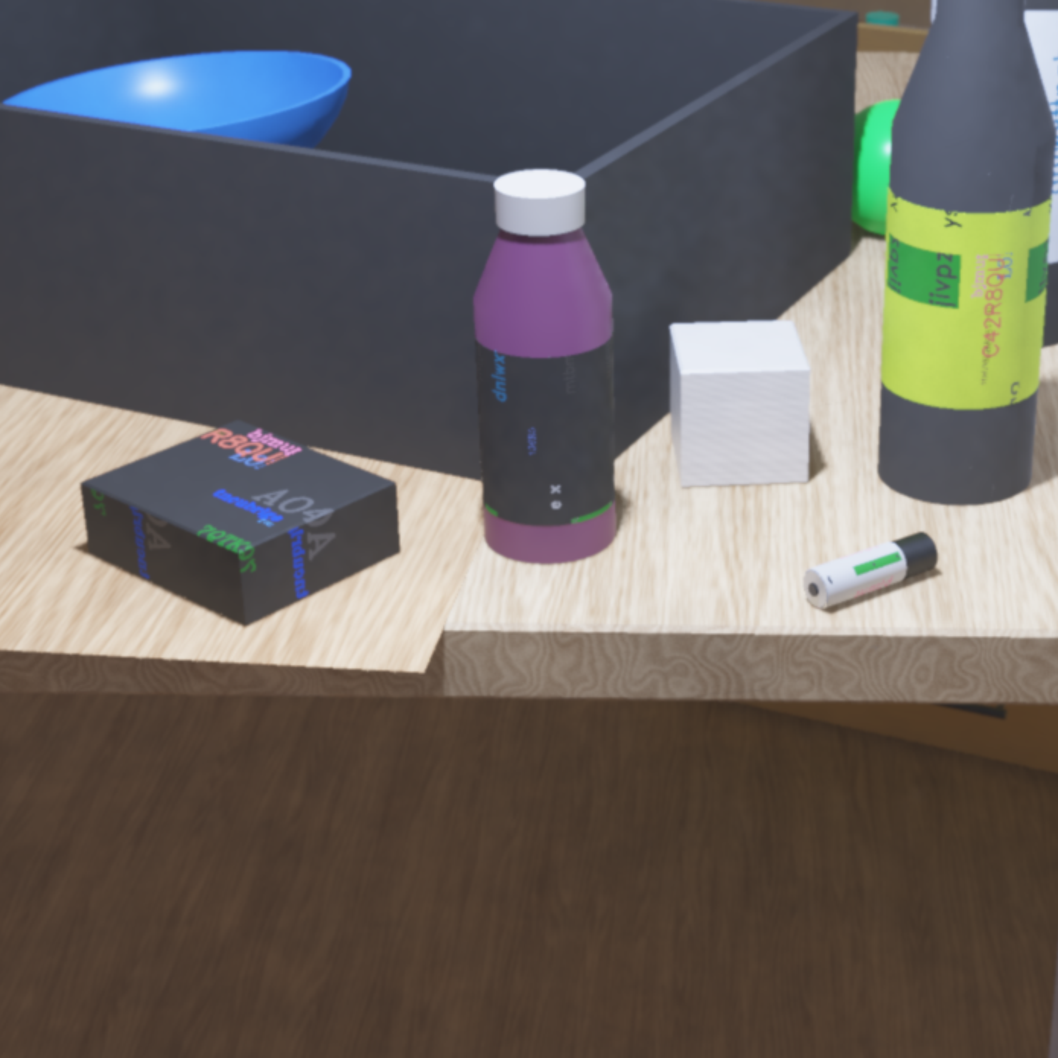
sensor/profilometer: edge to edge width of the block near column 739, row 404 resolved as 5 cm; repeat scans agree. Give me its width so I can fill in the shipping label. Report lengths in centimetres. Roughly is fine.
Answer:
5 cm
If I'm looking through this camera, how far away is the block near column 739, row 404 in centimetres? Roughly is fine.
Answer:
around 80 cm
